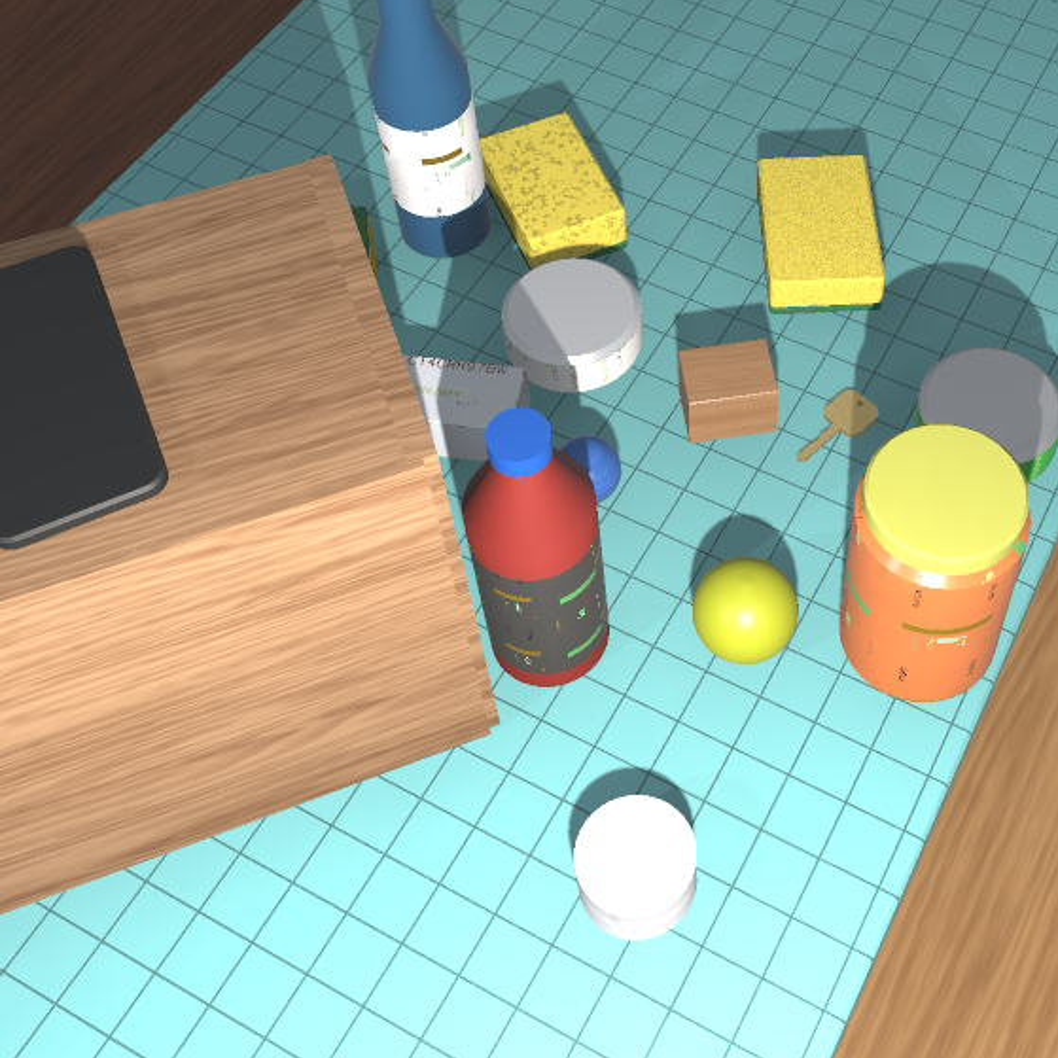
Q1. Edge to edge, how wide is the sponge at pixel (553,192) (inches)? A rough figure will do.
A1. 3 inches.

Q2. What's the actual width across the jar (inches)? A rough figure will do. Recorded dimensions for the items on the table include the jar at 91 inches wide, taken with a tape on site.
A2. That 91 inches doesn't fit this picture. I'd estimate 3 inches.

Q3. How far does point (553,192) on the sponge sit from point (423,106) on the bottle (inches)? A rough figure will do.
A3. 5 inches.

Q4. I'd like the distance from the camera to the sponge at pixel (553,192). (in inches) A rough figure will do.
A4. 41 inches.

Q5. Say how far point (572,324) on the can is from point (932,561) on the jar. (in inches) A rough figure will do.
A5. 12 inches.

